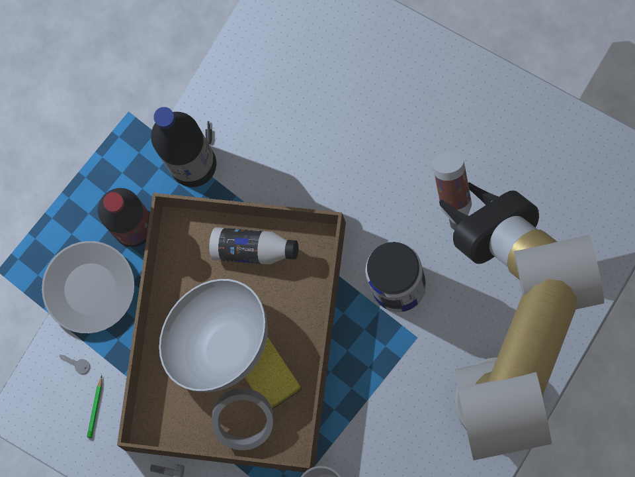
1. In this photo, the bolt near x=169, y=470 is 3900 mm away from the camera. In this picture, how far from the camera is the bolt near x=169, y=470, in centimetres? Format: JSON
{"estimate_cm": 390}
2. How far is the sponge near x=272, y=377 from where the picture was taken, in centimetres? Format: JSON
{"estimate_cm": 391}
